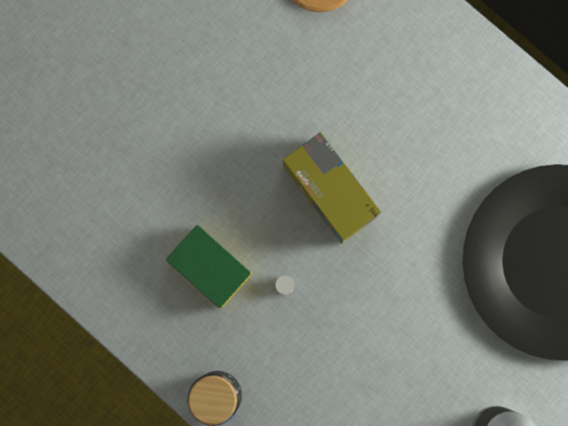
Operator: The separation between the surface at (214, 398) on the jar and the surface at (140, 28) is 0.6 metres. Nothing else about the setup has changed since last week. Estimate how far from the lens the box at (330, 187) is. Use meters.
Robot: 1.66
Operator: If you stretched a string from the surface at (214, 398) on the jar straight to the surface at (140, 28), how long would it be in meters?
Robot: 0.6
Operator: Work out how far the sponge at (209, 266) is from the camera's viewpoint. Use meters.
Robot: 1.69
